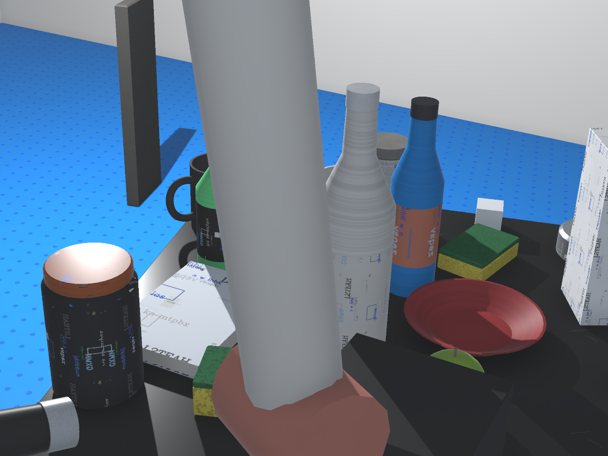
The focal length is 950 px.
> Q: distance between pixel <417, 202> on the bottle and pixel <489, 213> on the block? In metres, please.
Around 0.228 m
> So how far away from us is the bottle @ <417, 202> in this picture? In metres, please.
Around 1.046 m
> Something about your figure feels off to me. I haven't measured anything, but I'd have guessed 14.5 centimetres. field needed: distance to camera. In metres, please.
Around 1.046 m
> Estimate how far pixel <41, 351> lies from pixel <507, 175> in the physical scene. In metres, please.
Around 1.711 m
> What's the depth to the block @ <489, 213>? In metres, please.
Around 1.241 m
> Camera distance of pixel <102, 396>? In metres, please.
Around 0.893 m
